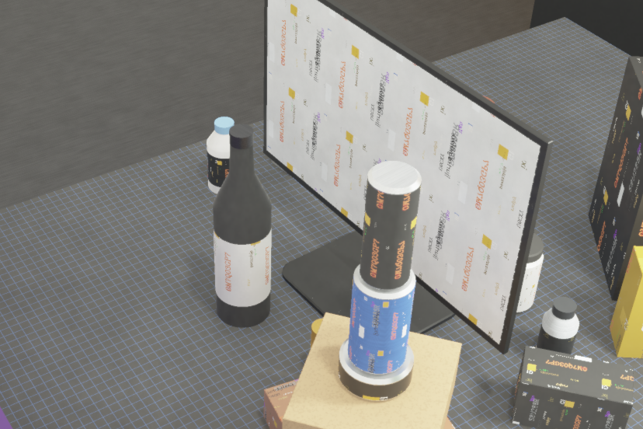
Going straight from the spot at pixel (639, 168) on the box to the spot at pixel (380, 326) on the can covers 50.3cm.
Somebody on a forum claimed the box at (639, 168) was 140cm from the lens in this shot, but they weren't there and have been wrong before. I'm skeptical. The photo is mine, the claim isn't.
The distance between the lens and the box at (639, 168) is 141.9cm.
